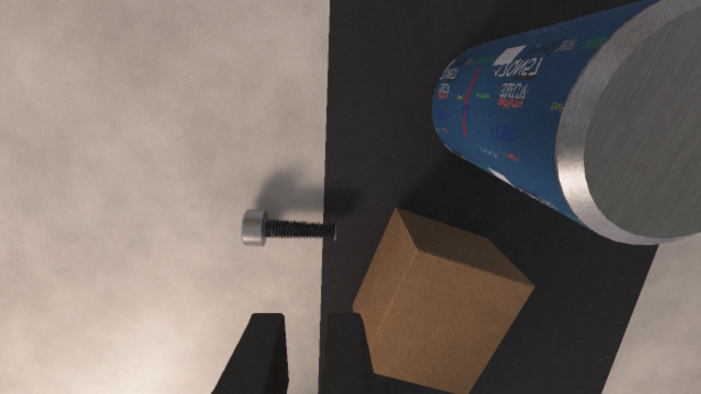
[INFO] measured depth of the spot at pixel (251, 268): 22.5 cm
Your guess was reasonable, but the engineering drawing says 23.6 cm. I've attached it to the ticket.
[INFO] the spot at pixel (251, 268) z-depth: 23.6 cm
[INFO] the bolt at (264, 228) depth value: 20.7 cm
